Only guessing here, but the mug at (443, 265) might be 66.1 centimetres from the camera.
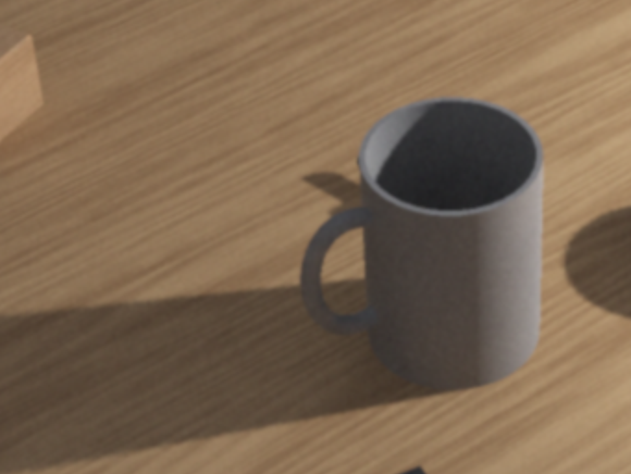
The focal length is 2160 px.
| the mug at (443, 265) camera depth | 100.7 centimetres |
